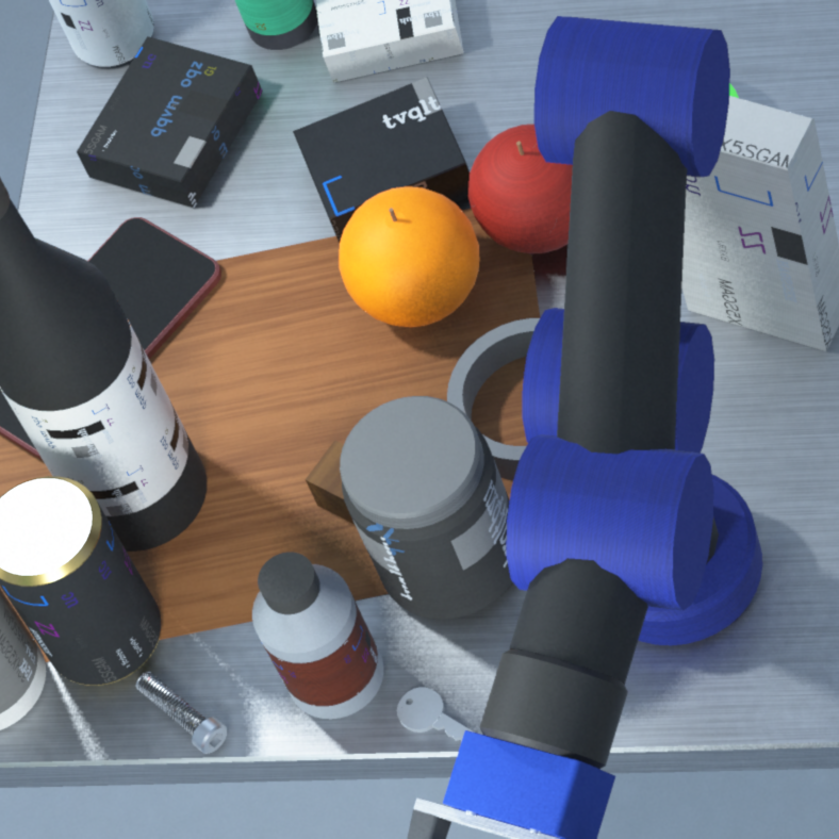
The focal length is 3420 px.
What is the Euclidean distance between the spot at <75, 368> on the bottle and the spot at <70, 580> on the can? approximately 0.4 feet
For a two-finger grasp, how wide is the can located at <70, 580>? approximately 0.2 feet
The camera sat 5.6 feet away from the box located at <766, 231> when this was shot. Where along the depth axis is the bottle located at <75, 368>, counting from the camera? approximately 5.4 feet
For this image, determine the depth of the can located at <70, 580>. approximately 5.4 feet
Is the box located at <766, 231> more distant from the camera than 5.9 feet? no
